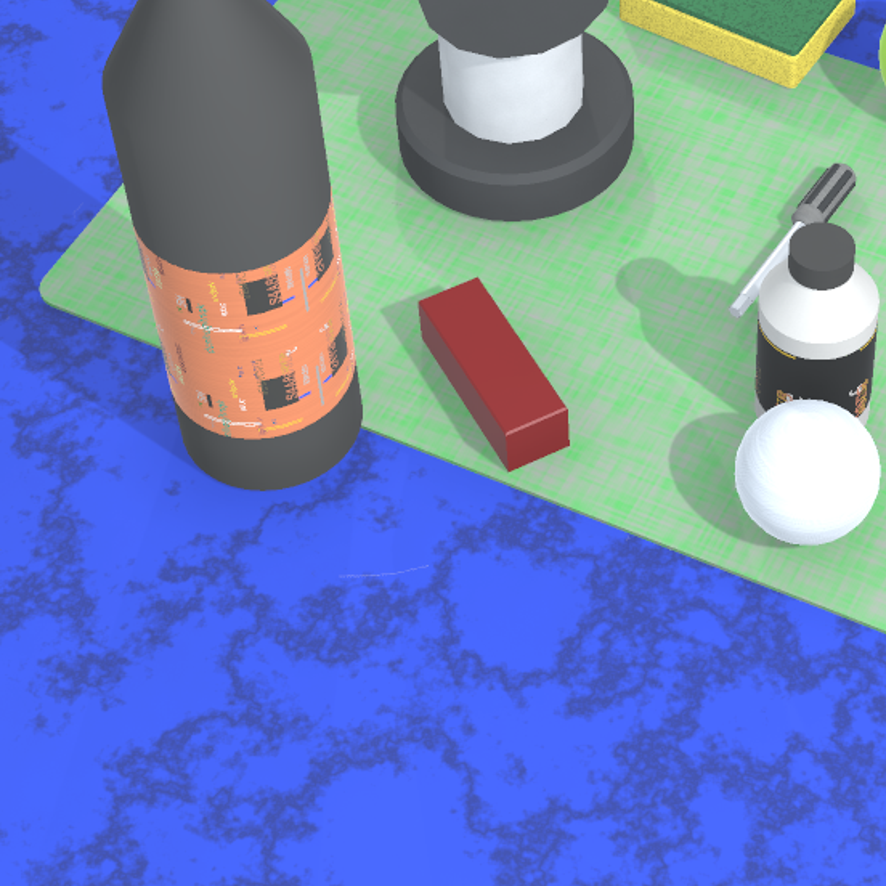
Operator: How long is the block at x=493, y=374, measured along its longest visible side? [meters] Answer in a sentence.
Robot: Along its longest axis, the block at x=493, y=374 measures 0.1 meters.
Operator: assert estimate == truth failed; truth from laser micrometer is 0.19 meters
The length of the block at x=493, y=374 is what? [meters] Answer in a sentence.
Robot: The true length of the block at x=493, y=374, not its pixel size, is 0.19 meters.
